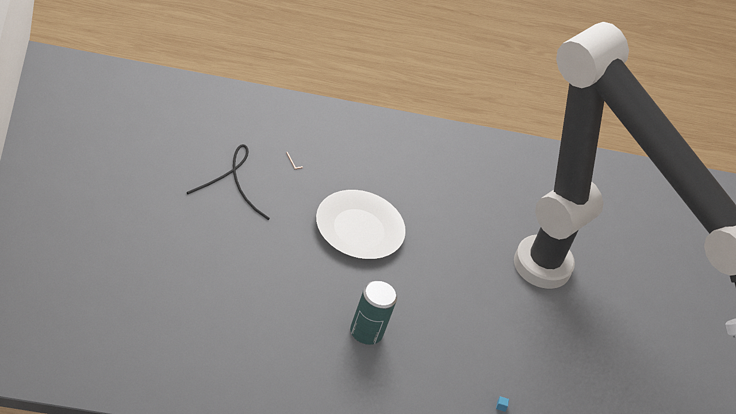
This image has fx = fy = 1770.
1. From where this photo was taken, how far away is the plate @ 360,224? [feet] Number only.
11.9
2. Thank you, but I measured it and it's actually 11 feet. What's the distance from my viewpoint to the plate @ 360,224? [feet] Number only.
11
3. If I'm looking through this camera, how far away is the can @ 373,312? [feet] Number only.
10.2
